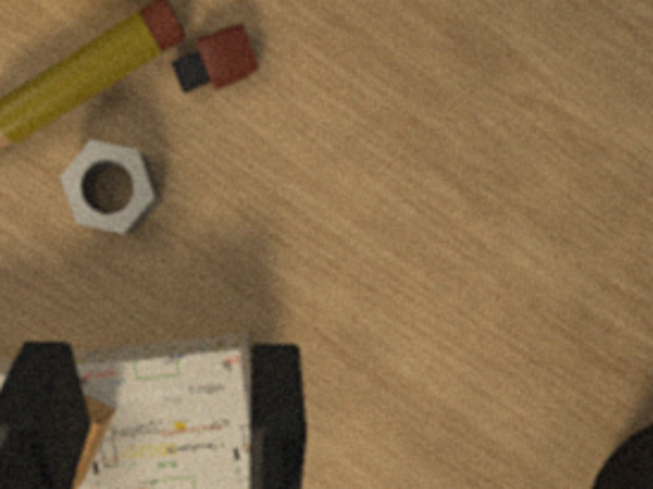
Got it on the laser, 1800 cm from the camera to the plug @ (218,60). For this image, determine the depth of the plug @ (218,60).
It looks closer to 21.7 cm, so I'd double-check that 1800 cm.

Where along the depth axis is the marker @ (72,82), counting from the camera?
20.6 cm

